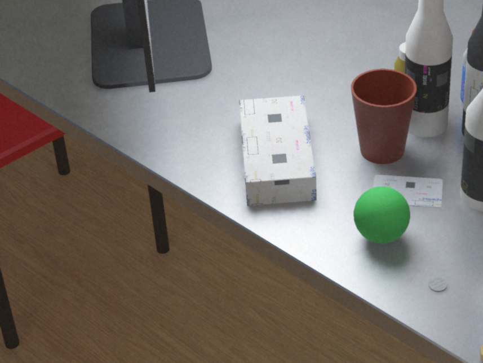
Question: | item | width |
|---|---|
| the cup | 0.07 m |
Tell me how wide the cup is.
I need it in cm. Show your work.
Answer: Real span: about 7.0 cm (from the question)
There's nothing to calculate: the width is 7.0 cm.
